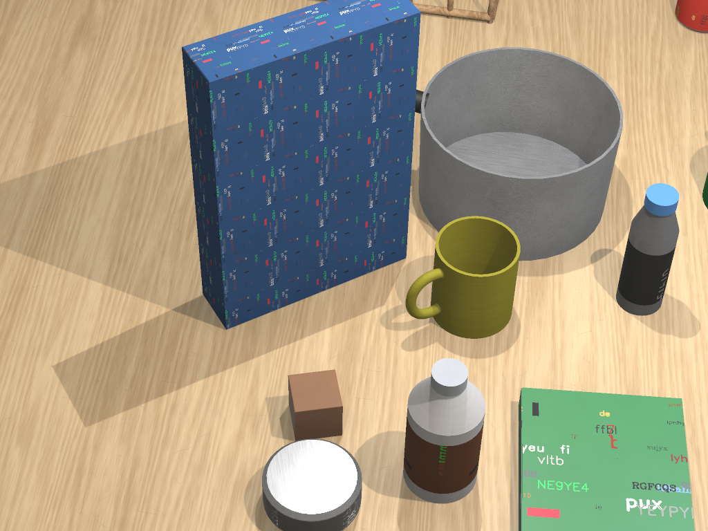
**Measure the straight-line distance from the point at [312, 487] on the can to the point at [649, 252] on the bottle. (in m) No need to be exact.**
0.4 m

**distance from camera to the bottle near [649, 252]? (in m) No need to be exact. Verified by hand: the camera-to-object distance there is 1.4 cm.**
That 1.4 cm doesn't fit this picture. I'd estimate 1.4 m.

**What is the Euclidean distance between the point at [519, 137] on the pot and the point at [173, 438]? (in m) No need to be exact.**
0.5 m

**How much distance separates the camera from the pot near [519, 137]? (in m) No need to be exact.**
1.6 m

